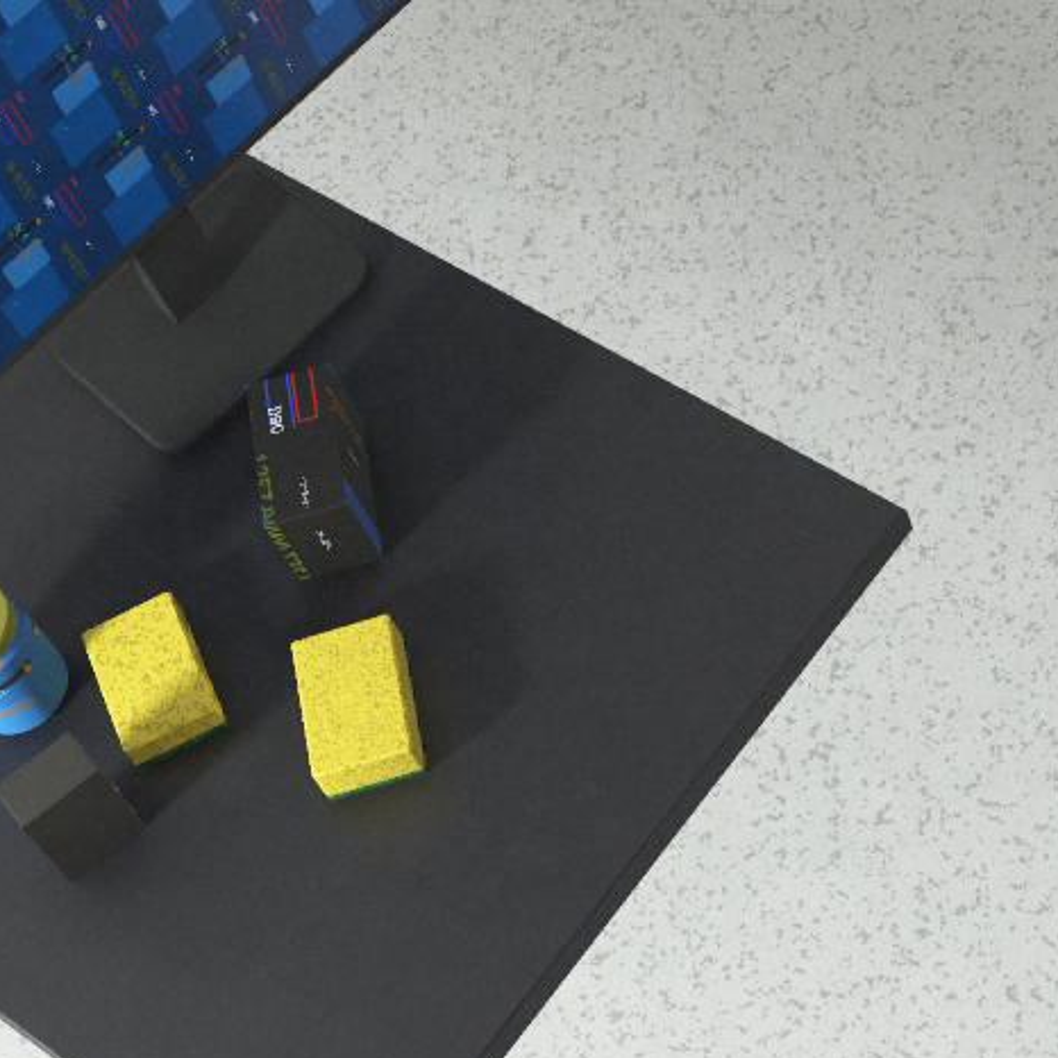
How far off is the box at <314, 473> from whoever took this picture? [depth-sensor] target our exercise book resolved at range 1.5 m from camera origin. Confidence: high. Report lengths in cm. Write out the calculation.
Physical size ≈ 14.9 cm
Edges: (297, 370), (328, 572)
Size in the image = √((328 − 297)² + (572 − 370)²) = 204 px
Focal length ≈ 3560 px
Depth = focal length × physical size / size in the image = 3560 × 14.9 / 204 = 260.0 cm
